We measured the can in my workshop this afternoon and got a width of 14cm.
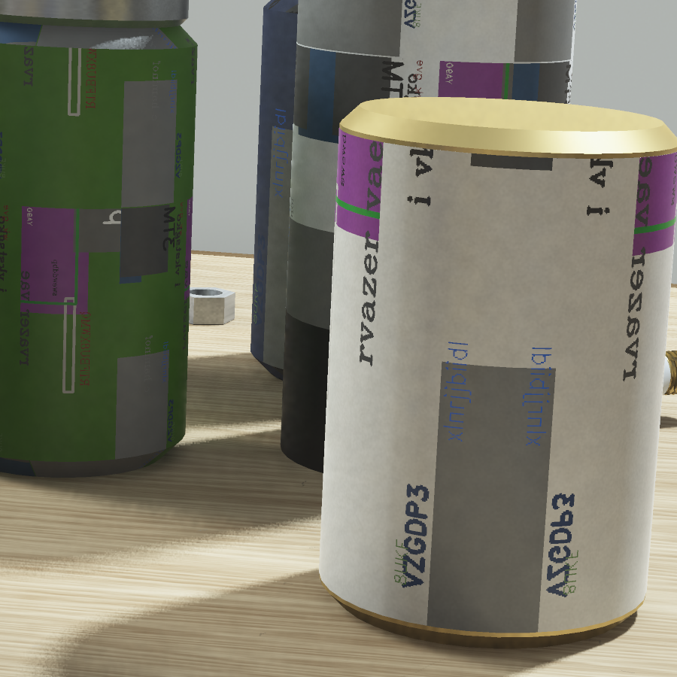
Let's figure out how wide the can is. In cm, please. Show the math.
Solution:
Real size = 14.0 cm (as stated)
So the width is 14.0 cm.
